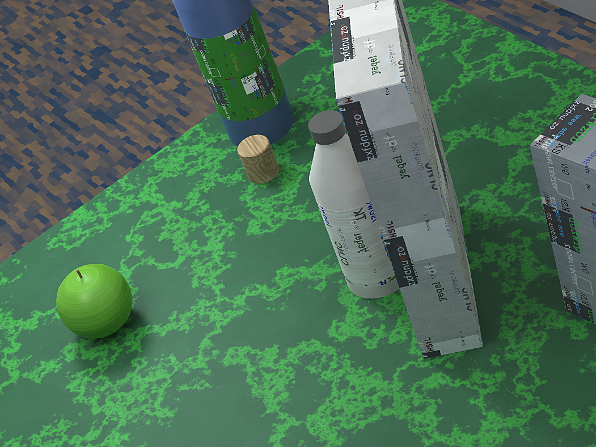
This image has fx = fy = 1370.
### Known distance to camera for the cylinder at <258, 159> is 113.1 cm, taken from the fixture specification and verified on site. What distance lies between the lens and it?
113.1 cm

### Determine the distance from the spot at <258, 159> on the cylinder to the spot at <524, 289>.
Roughly 26.4 cm

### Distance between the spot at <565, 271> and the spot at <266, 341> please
Roughly 23.1 cm

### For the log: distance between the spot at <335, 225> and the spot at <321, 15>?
Roughly 165.7 cm

